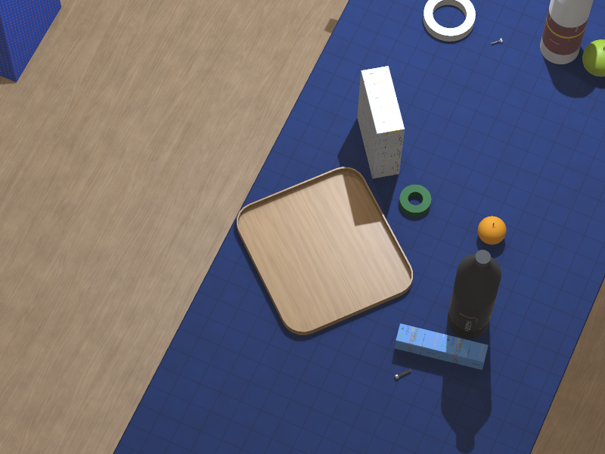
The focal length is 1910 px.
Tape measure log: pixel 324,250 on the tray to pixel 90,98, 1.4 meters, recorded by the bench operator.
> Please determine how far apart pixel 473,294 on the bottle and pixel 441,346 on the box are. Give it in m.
Straight line: 0.22 meters.
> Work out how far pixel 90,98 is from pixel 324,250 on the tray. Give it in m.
Straight line: 1.4 meters.
